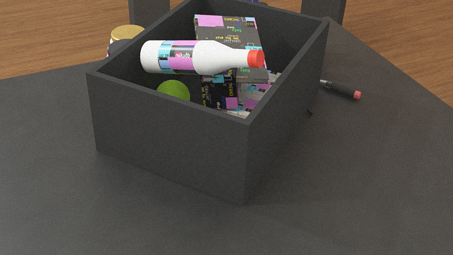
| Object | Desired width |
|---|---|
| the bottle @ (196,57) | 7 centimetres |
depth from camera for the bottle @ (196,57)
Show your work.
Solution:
True size ≈ 5.8 cm
Opposite edges: (202, 40), (202, 74)
Apparent size = 74 − 40 = 34 px
Focal length ≈ 540 px
Distance = focal length × true size ÷ apparent size = 540 × 5.8 ÷ 34 = 92.1 cm
